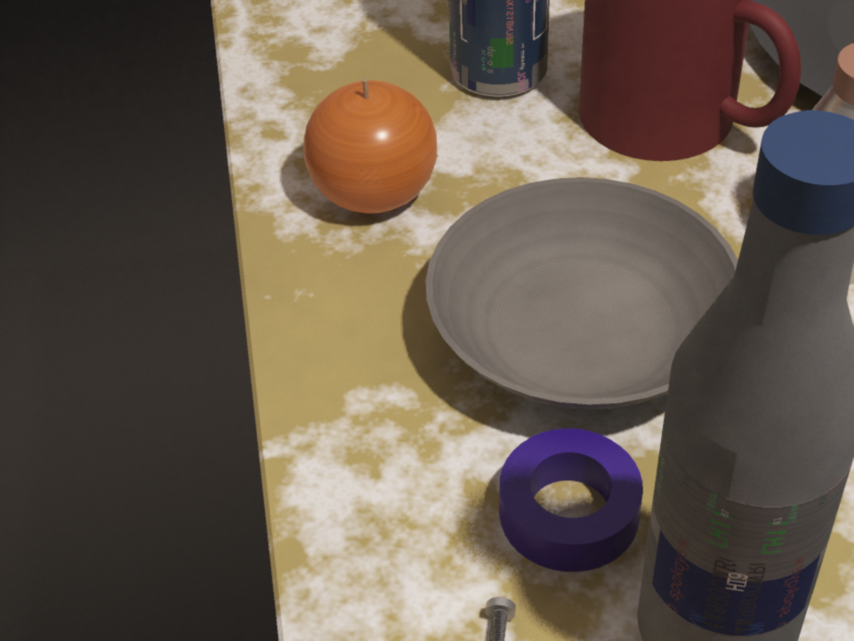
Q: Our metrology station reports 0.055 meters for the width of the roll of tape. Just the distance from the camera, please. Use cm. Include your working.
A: Real span ≈ 5.5 cm (your figure)
Edges: (499, 500), (641, 500)
Span in the image = 641 - 499 = 142 px
Focal length ≈ 1390 px
Depth = focal length × real span / span in the image = 1390 × 5.5 / 142 = 53.8 cm
